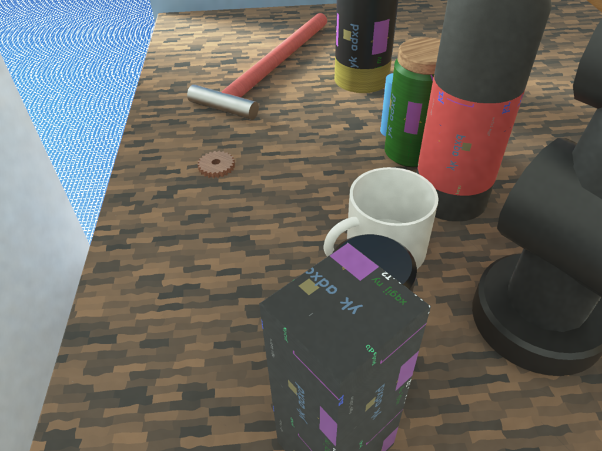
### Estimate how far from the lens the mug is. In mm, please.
566 mm

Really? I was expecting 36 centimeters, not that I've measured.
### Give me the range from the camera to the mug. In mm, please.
566 mm

